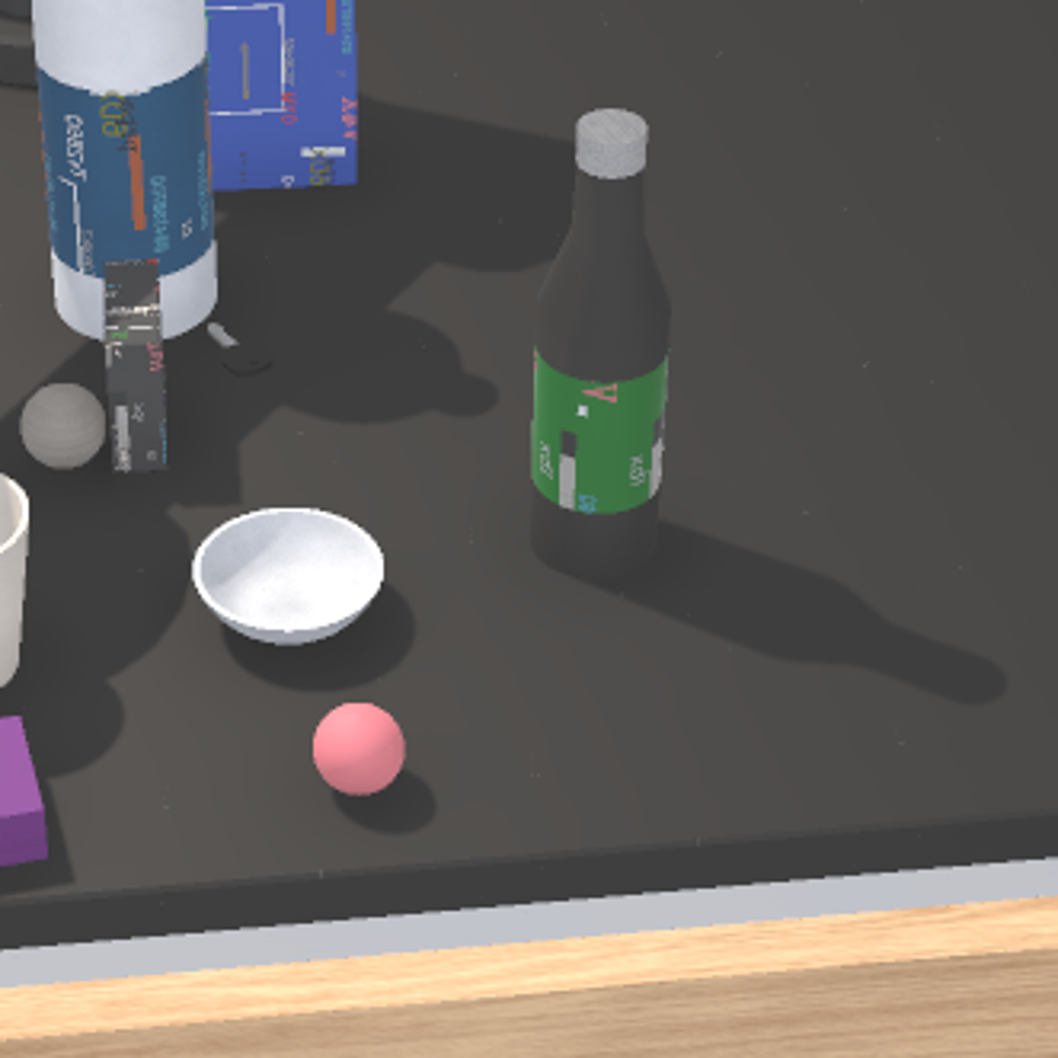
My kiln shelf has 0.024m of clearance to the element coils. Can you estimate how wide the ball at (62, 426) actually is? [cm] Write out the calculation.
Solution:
Distance from the camera ≈ 146.4 cm
Edges: (33, 455), (92, 396)
Size in the image = sqrt((92 - 33)^2 + (455 - 396)^2) = 83 px
Focal length ≈ 2960 px
Actual size = distance from the camera * size in the image / focal length = 146.4 * 83 / 2960 = 4.1 cm
